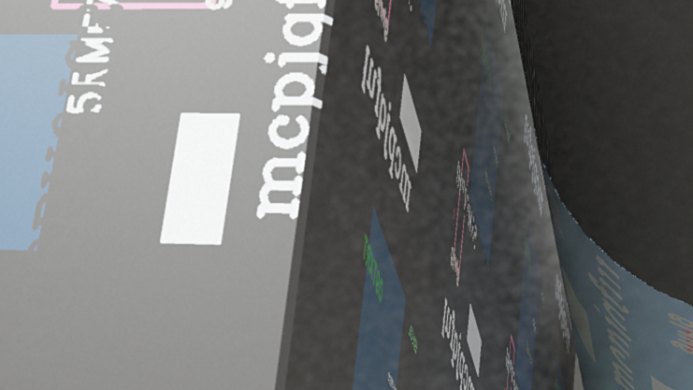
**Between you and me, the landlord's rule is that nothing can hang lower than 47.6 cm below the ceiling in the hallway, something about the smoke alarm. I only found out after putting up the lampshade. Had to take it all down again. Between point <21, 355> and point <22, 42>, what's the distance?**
3.7 cm.

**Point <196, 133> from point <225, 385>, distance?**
2.9 cm.

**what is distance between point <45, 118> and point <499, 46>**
14.6 cm.

